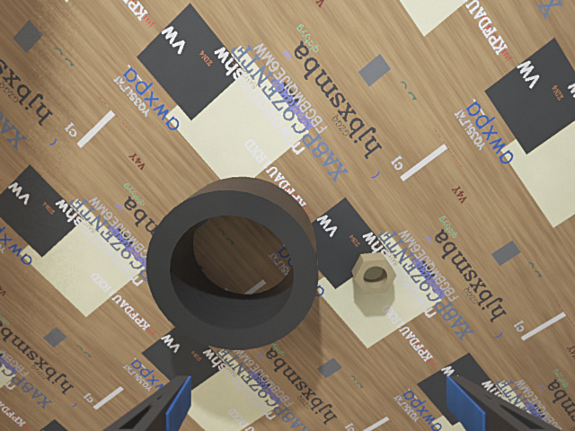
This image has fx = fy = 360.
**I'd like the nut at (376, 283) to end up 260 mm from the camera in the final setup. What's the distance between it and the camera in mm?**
261

